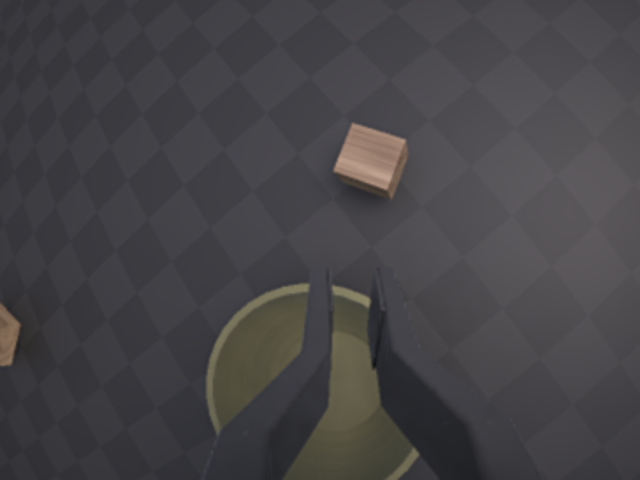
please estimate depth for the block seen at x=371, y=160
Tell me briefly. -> Estimated at 172mm.
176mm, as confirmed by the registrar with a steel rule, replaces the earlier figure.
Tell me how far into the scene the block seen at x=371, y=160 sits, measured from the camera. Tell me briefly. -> The camera is 176mm from the block seen at x=371, y=160.
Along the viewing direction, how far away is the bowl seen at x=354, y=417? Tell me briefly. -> That's 184mm.
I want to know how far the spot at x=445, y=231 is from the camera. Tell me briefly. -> The camera is 187mm from the spot at x=445, y=231.
